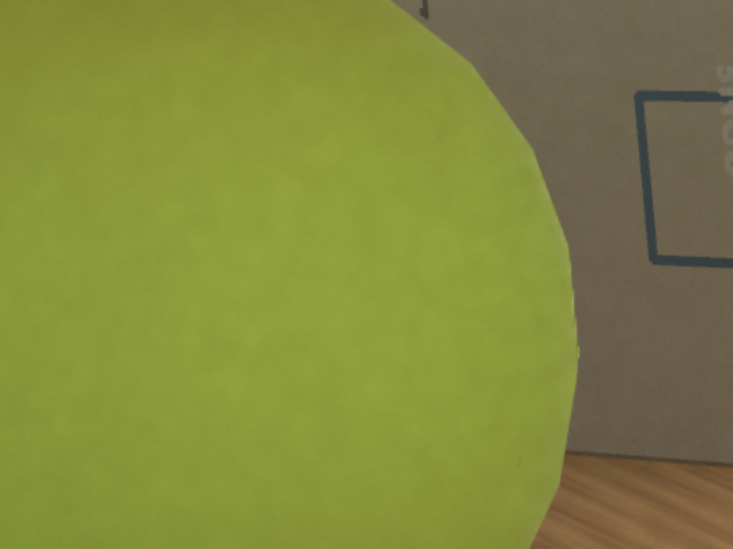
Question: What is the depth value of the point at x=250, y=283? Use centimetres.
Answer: 30.6 centimeters

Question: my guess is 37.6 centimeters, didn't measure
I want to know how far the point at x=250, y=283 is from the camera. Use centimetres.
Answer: 30.6 centimeters

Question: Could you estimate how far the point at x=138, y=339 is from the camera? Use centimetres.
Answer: 30.4 centimeters

